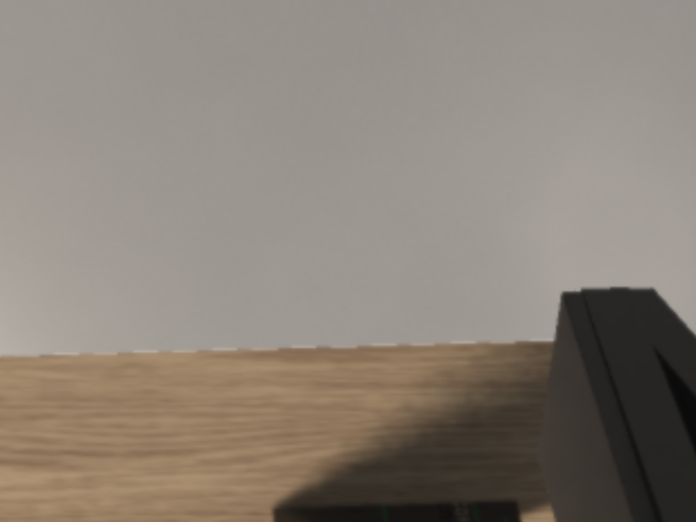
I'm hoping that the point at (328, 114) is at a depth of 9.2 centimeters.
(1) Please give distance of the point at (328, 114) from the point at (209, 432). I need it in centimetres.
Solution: 135.9 centimeters
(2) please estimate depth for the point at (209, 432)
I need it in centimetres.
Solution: 161 centimeters
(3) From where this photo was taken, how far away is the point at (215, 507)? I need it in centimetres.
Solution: 167.9 centimeters
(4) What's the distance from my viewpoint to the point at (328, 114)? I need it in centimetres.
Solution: 27.2 centimeters
